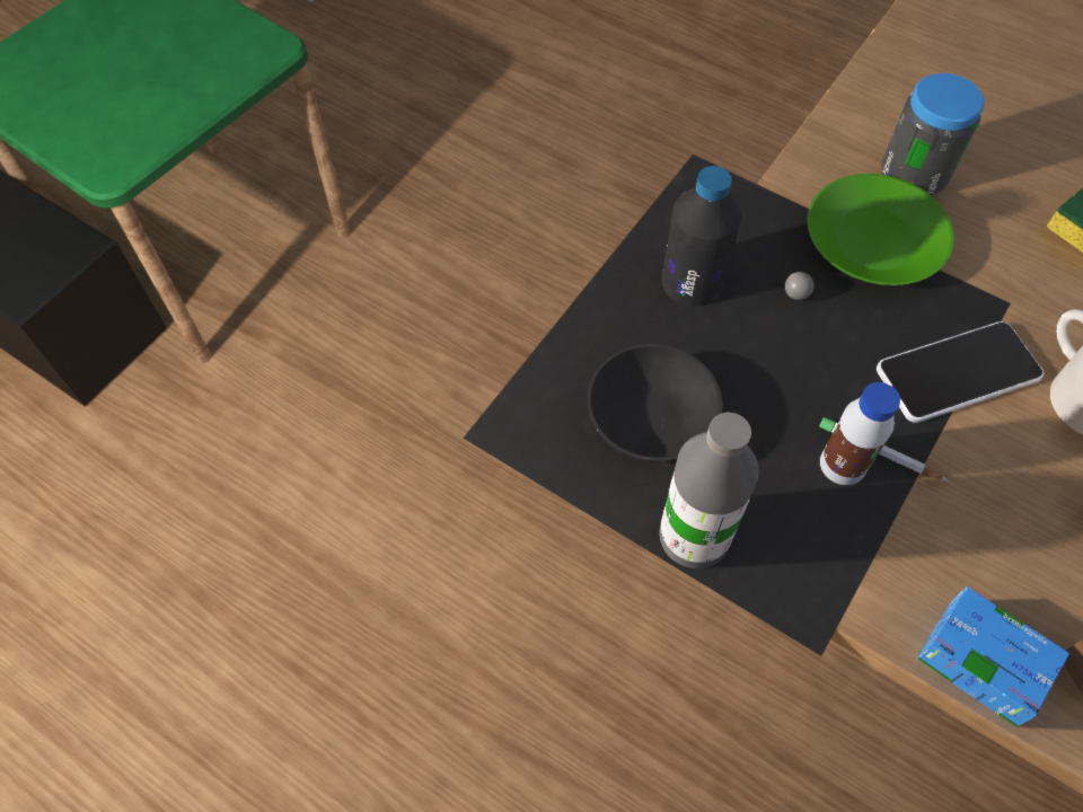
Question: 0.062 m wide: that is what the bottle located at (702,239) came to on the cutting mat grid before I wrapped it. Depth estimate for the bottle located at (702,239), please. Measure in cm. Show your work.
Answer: Real size ~ 6.2 cm (as stated)
Edge pixels: (670, 228), (735, 244)
Size in the image = sqrt((735 - 670)**2 + (244 - 228)**2) = 67 px
Focal length ~ 990 px
Distance from the camera = focal length * real size / size in the image = 990 * 6.2 / 67 = 91.6 cm
